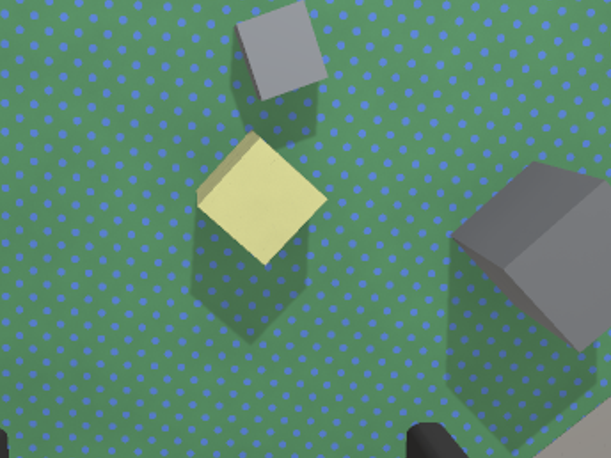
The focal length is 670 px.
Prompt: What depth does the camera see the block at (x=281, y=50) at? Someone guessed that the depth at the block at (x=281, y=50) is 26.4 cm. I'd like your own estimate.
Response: The block at (x=281, y=50) sits about 29.4 cm away.

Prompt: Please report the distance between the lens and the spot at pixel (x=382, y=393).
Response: I'd say 36.7 cm.

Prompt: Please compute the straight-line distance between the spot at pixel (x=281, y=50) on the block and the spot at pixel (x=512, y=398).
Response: roughly 22.1 cm

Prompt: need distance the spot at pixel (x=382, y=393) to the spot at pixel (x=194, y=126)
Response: About 17.1 cm, straight-line.

